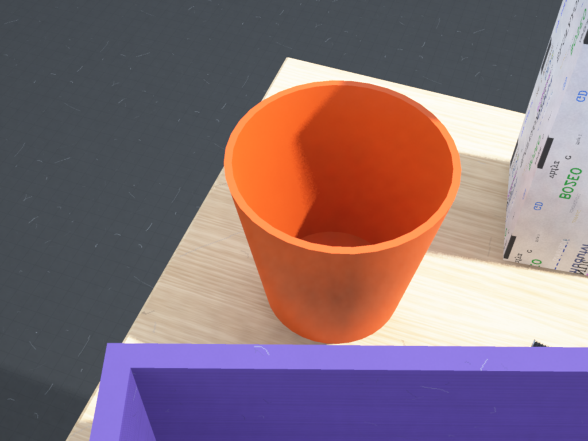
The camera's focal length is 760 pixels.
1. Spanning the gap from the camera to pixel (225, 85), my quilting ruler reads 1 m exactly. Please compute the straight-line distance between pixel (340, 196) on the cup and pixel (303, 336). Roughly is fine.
Approx. 0.05 m.
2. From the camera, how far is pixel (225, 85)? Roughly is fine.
1 m.
